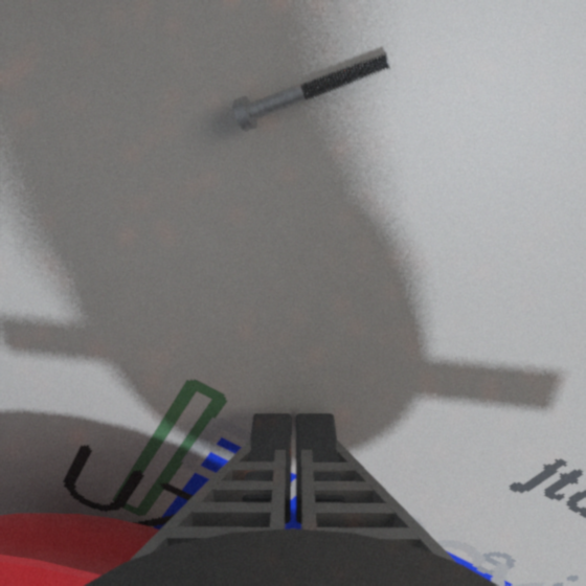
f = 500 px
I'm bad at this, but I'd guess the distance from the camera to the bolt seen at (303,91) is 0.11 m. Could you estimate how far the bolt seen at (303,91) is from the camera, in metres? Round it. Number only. 0.08
